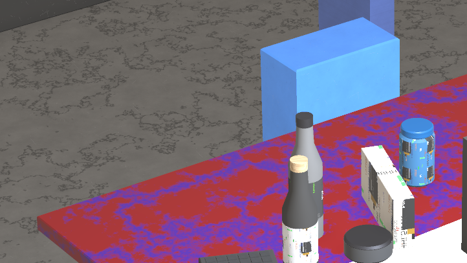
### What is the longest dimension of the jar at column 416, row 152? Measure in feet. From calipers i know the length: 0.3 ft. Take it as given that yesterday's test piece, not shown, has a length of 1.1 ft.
0.3

